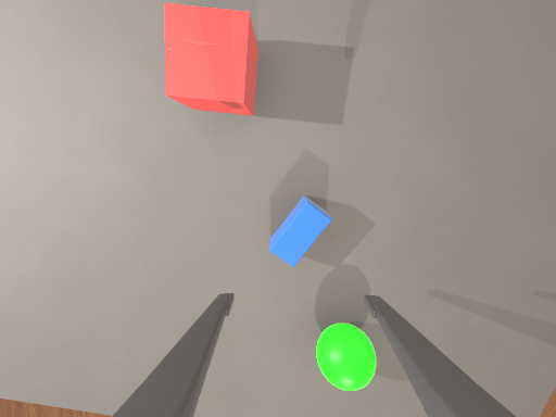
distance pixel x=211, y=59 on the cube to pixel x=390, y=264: 237mm
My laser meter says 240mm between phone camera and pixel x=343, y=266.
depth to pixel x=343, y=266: 240mm
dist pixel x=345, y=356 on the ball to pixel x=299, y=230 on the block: 119mm
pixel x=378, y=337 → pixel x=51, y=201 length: 365mm
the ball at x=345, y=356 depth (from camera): 206mm
